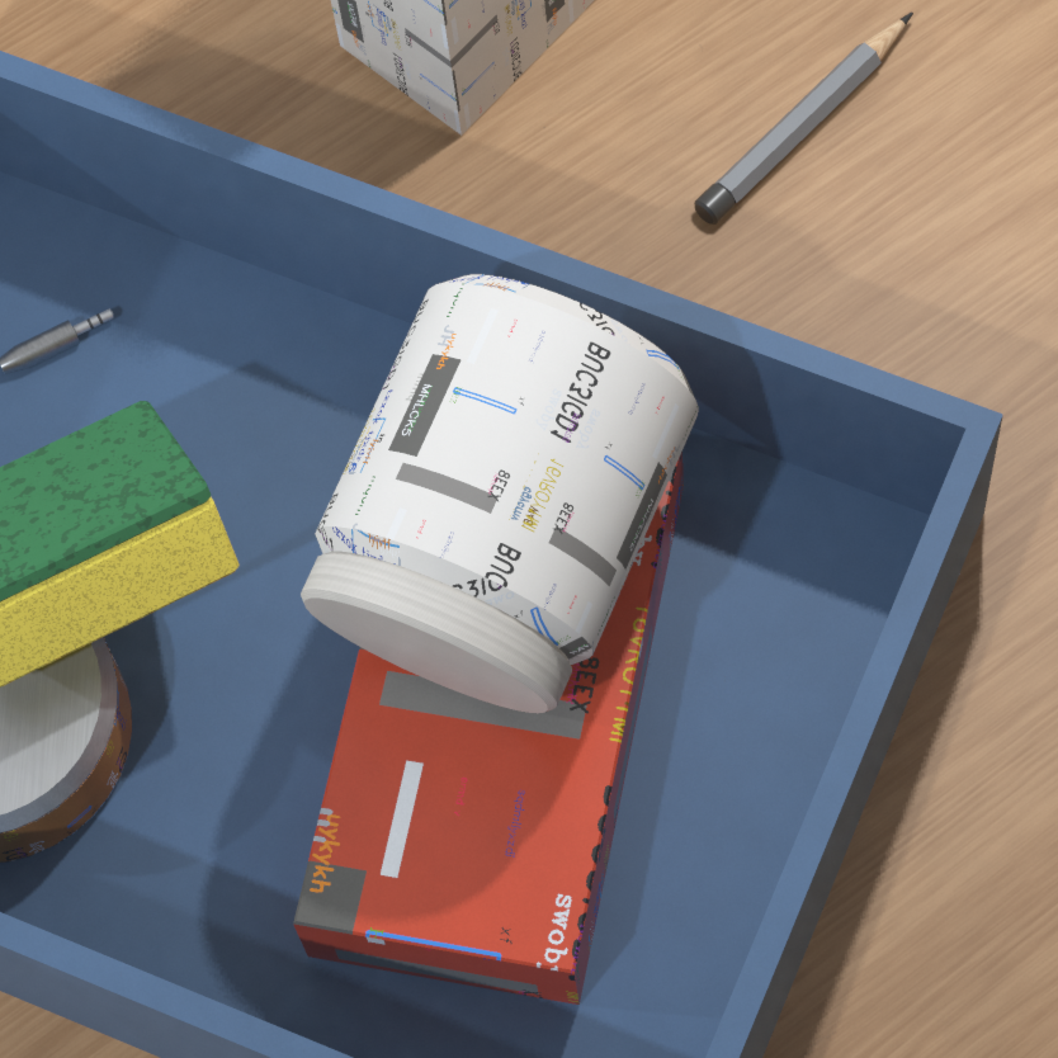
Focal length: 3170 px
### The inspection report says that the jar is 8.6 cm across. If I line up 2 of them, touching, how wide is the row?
That comes to 17.2 cm.

